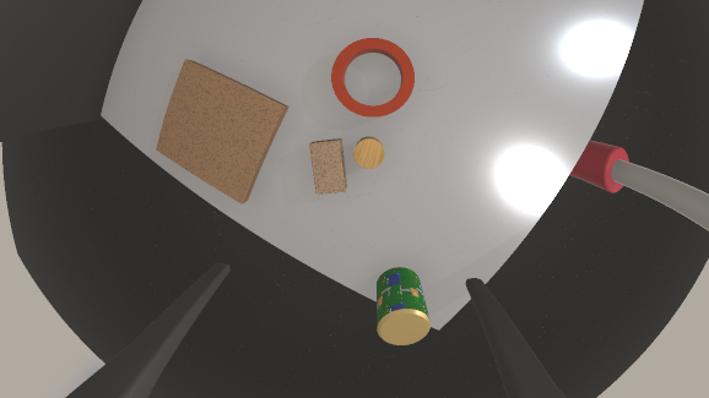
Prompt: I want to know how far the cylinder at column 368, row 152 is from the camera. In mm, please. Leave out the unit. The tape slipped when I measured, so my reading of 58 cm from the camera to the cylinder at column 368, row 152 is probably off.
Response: 326

